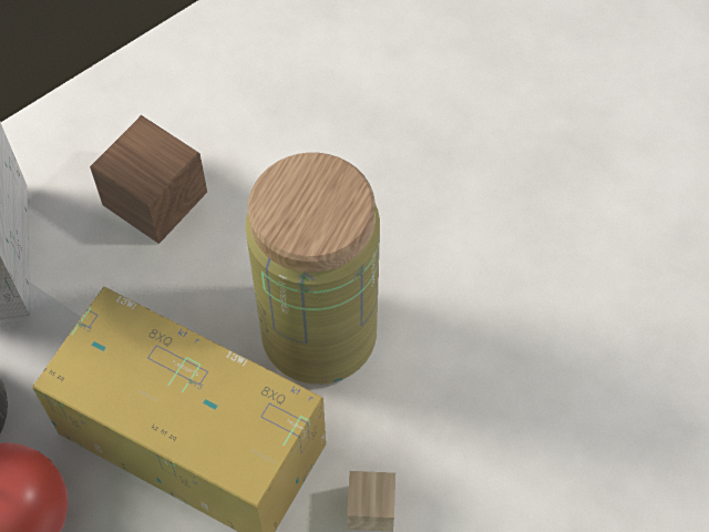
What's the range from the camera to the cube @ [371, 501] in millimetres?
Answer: The depth is 690 millimetres.
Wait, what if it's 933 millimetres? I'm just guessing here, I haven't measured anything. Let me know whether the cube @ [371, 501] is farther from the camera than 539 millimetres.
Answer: yes
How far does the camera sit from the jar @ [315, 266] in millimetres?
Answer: It's 623 millimetres away.
